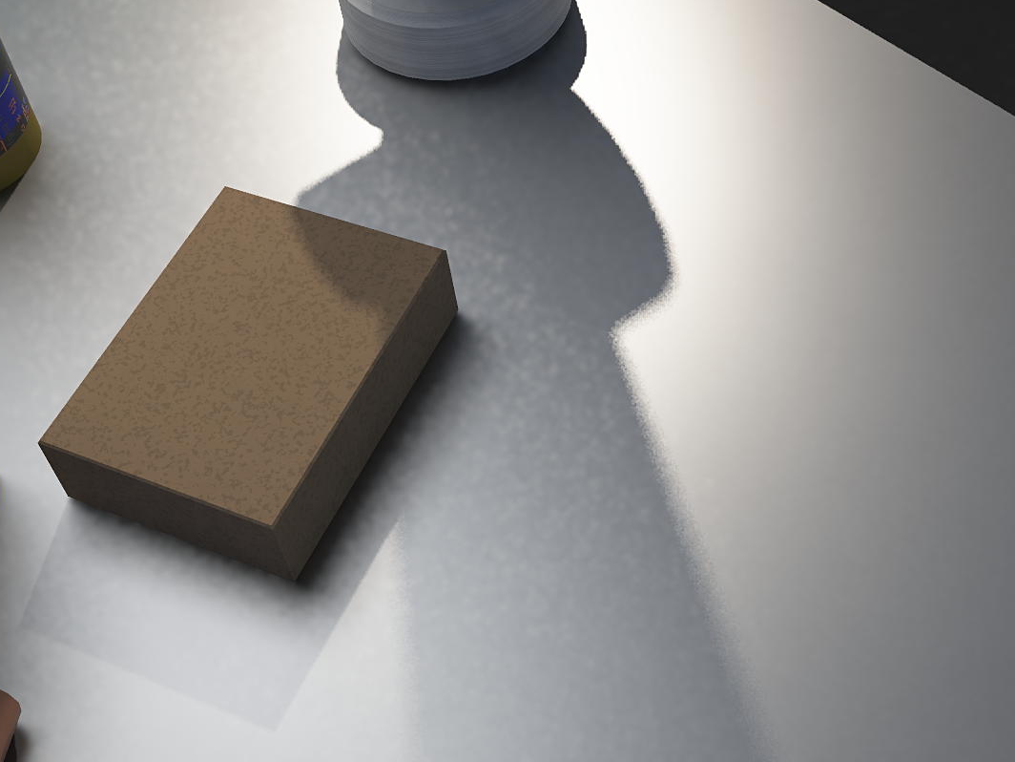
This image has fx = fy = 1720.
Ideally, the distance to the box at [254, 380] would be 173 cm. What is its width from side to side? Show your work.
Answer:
Depth ≈ 57.8 cm
Opposite edges: (140, 303), (376, 445)
Span in the image = √((376 - 140)² + (445 - 303)²) = 275 px
True span = depth · span in the image / focal length = 57.8 · 275 / 1720 = 9.2 cm
